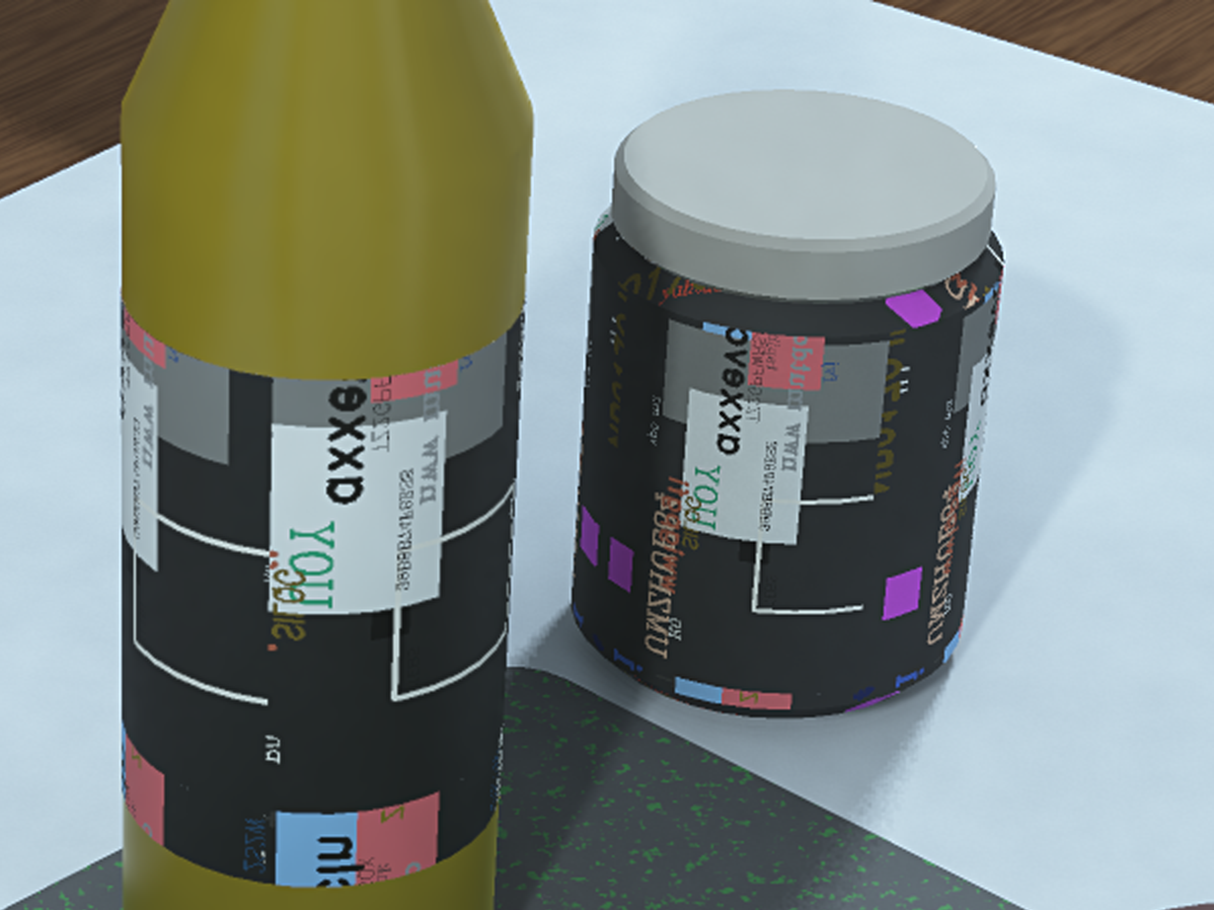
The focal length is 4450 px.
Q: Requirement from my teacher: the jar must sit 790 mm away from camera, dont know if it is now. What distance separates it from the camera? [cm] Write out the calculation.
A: Real size ~ 13.9 cm
Opposite edges: (765, 715), (809, 93)
Apparent size = sqrt((809 - 765)**2 + (715 - 93)**2) = 624 px
Distance from the camera = focal length * real size / apparent size = 4450 * 13.9 / 624 = 99.1 cm
